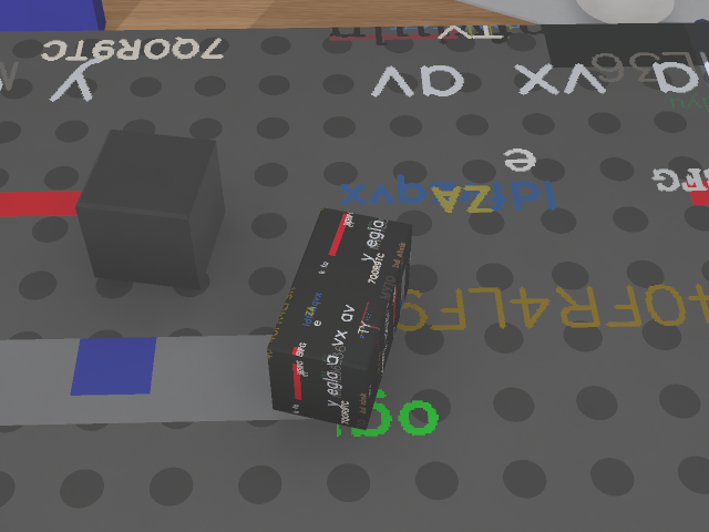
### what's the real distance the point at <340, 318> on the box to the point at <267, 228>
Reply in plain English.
I'd say 9.3 cm.

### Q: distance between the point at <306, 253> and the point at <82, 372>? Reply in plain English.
9.7 cm

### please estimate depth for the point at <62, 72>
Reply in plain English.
It's roughly 51.5 cm from the lens.

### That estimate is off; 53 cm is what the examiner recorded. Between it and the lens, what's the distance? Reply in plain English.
You said it's 53 cm.

